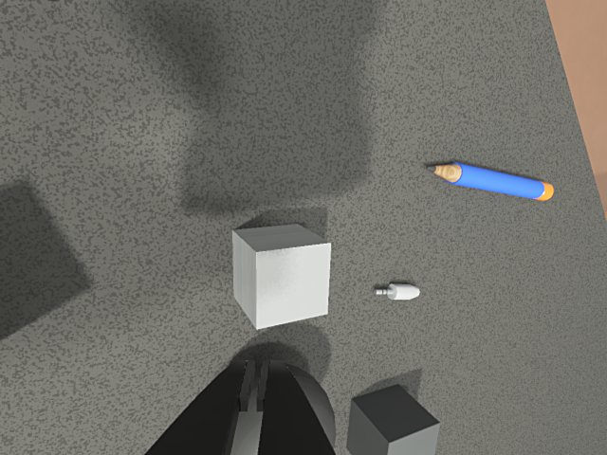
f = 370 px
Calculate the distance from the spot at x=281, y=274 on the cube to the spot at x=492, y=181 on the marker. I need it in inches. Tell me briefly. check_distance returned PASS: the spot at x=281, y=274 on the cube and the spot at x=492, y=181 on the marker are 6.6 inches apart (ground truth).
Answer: You said it's 6.6 inches.
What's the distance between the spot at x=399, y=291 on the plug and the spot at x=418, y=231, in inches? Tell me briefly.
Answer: It comes to 1.7 inches.
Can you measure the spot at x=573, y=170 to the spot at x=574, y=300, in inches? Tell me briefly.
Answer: I get 5.4 inches.
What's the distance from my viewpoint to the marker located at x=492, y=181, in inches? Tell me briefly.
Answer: The depth is 9.9 inches.
